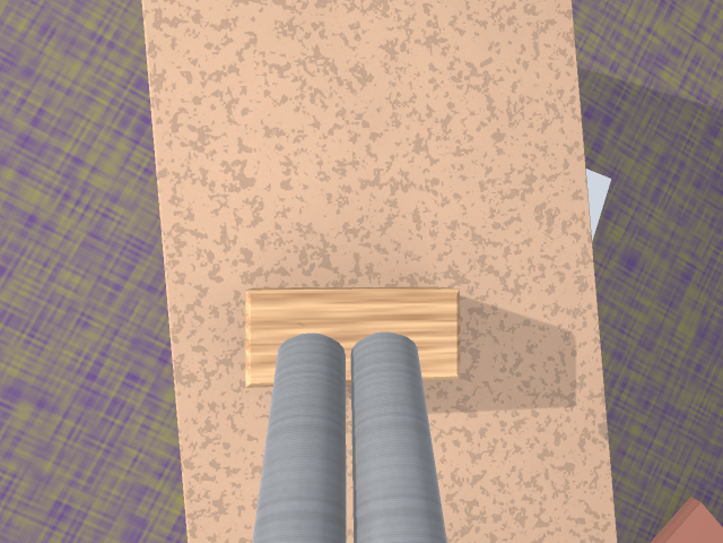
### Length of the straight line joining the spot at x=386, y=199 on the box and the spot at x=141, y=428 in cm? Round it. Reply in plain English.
The 3D distance between the spot at x=386, y=199 on the box and the spot at x=141, y=428 comes to 17 centimetres.

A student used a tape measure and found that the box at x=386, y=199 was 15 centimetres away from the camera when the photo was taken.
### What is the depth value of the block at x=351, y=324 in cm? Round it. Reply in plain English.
The z-distance from the camera to the block at x=351, y=324 is 12 centimetres.

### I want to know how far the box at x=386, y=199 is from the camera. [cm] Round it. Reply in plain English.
In camera coordinates, the box at x=386, y=199 has a depth of 15 centimetres.

